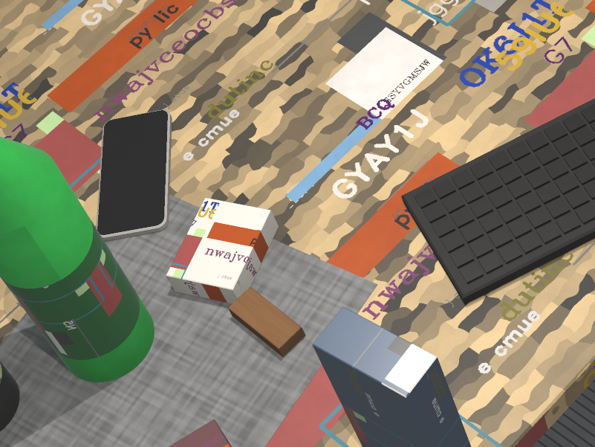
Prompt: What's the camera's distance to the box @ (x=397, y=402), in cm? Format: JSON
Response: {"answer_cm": 118.7}

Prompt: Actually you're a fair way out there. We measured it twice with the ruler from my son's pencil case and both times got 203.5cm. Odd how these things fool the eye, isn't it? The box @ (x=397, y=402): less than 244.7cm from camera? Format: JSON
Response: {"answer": true}

